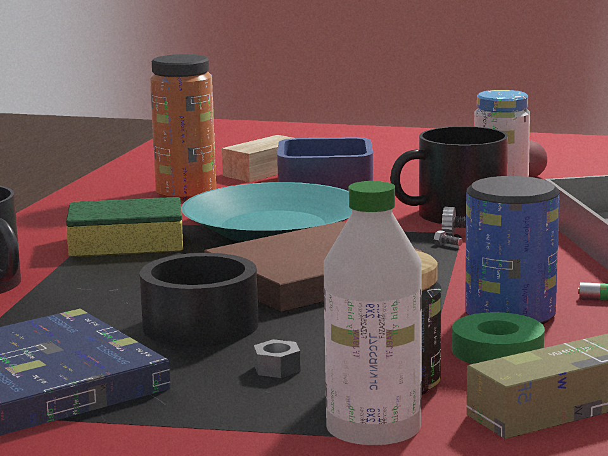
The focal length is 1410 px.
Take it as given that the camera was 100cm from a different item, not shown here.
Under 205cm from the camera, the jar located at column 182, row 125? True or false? true
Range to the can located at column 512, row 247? approximately 110.8cm
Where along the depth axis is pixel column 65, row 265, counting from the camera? approximately 131.7cm
